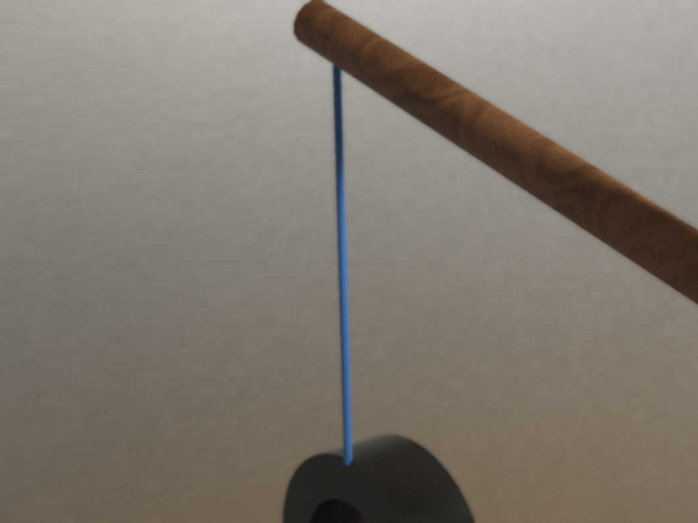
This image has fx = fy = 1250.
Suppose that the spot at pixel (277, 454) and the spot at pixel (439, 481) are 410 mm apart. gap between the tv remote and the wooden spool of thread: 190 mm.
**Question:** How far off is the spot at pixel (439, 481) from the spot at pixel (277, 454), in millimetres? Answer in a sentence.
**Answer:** Measured point to point, the spot at pixel (277, 454) and the spot at pixel (439, 481) are 410 mm apart.

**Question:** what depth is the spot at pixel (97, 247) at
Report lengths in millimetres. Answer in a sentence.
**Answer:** Measured from the camera, the spot at pixel (97, 247) is 577 mm away.

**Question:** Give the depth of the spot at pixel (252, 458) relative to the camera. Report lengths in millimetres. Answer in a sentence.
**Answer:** Along the camera's viewing axis, the spot at pixel (252, 458) is 672 mm out.

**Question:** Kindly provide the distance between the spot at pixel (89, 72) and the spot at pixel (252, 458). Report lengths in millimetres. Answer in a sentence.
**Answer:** The spot at pixel (89, 72) and the spot at pixel (252, 458) are 229 mm apart.

